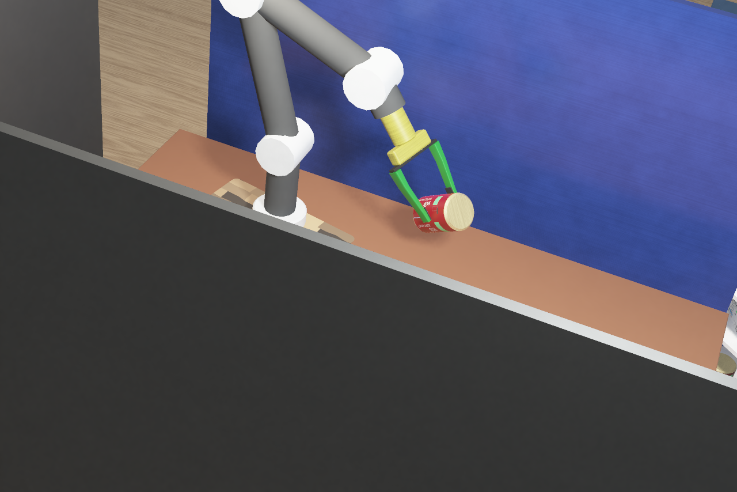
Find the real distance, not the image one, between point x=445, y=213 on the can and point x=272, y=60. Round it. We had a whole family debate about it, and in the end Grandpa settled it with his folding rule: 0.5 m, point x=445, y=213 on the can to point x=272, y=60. 0.5 m.
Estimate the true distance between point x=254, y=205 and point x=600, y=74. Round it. Around 0.9 m.
